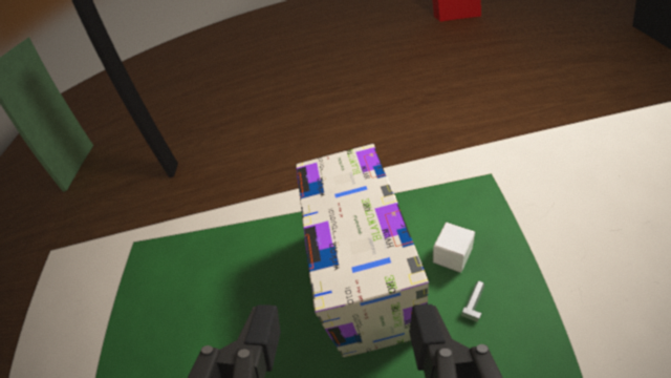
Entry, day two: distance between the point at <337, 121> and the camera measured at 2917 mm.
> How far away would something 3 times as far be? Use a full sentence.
That comes to 8751 mm.
